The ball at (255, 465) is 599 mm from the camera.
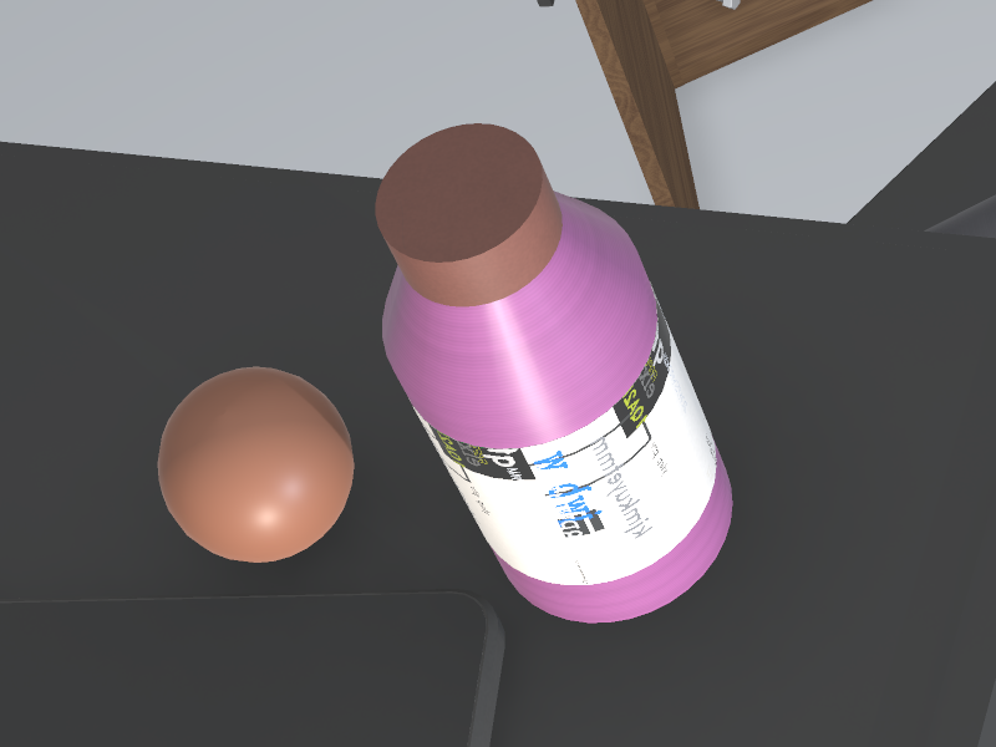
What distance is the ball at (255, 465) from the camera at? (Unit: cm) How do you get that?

Depth ≈ 59.9 cm (as stated)
So the depth is 59.9 cm.
